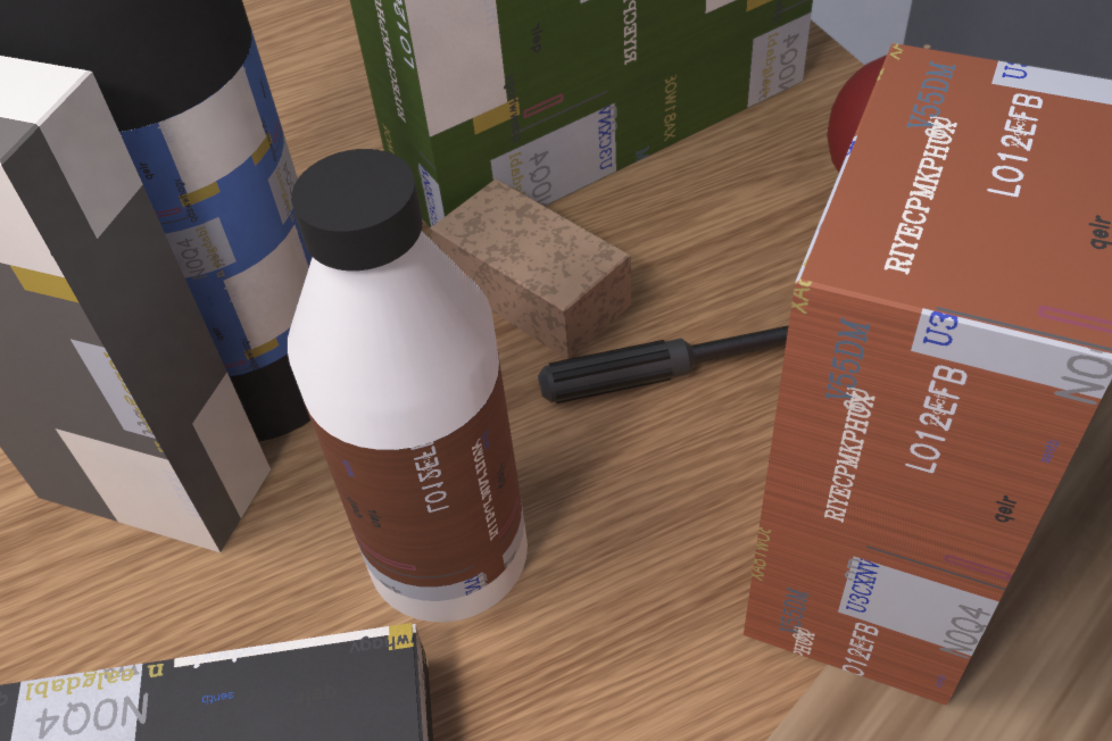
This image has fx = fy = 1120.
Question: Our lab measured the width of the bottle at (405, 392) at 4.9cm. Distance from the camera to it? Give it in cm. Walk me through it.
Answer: Actual span = 4.9 cm (as stated)
Opposite edges: (310, 419), (497, 350)
Apparent span = sqrt((497 - 310)**2 + (419 - 350)**2) = 199 px
Distance from the camera = focal length * actual span / apparent span = 1120 * 4.9 / 199 = 27.6 cm
